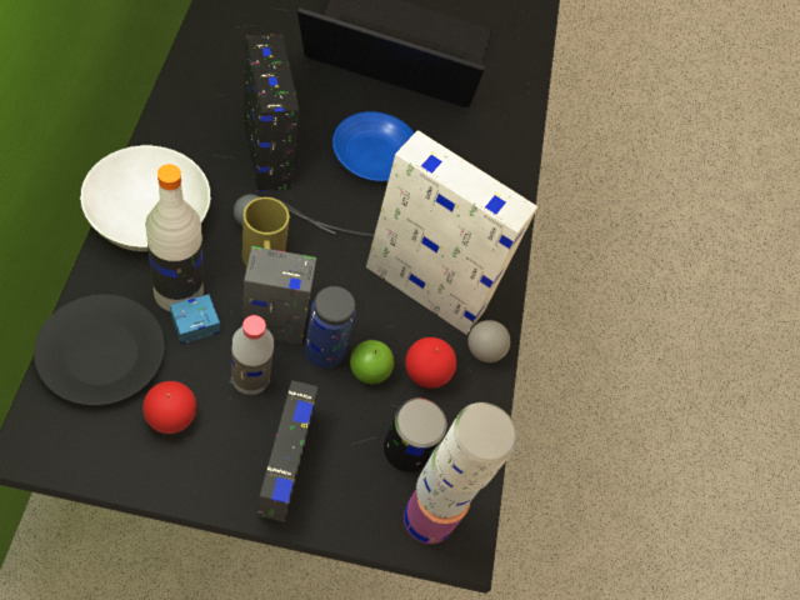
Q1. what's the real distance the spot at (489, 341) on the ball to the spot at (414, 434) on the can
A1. 0.23 m

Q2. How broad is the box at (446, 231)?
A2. 0.21 m

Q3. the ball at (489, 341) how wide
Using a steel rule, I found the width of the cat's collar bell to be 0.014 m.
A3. 0.06 m

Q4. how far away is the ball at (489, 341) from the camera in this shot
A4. 1.38 m

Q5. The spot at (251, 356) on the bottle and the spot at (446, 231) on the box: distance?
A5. 0.33 m

